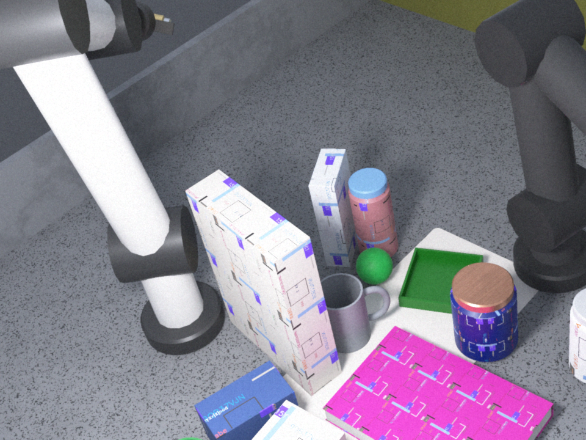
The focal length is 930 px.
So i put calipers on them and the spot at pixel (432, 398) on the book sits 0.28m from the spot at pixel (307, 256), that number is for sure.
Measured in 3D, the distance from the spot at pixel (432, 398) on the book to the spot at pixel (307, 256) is 0.28m.
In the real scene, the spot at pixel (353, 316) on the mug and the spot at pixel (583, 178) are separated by 0.39m, point to point.
